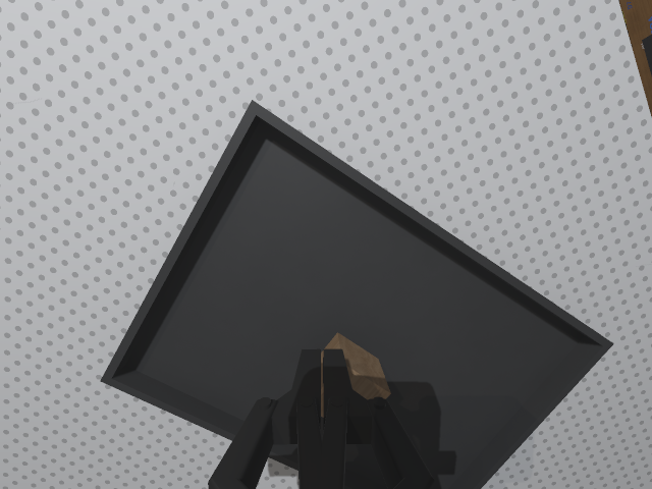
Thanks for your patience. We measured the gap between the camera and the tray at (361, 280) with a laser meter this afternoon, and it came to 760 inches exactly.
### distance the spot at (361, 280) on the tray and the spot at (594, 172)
6.5 inches

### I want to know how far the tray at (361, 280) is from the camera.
It looks closer to 7.4 inches, so I'd double-check that 760 inches.

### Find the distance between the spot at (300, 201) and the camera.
6.8 inches

